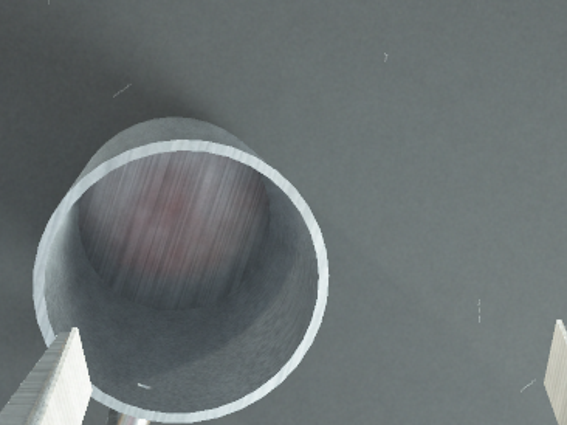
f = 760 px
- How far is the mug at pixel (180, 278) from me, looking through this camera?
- 32.2 centimetres.
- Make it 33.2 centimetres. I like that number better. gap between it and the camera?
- 32.2 centimetres.
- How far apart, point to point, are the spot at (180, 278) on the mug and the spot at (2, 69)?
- 10.8 centimetres.
